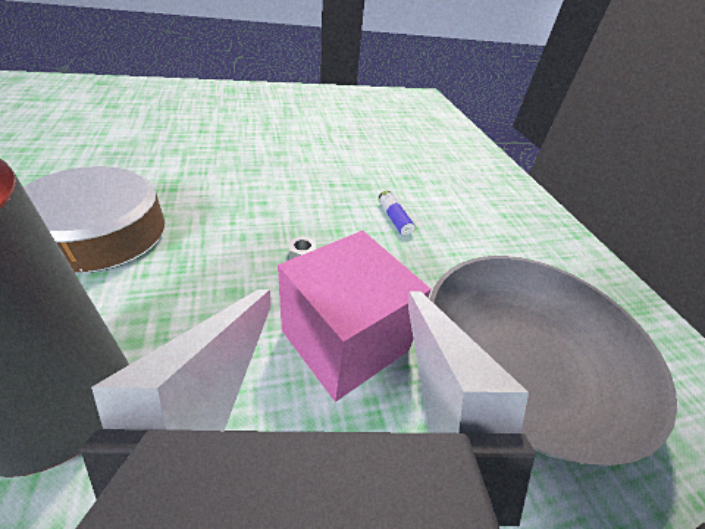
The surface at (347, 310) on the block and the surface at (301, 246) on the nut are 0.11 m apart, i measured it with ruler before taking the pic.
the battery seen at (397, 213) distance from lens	0.279 m
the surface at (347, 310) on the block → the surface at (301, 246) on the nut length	0.11 m
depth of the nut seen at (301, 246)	0.254 m
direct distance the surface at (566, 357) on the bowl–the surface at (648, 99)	0.491 m
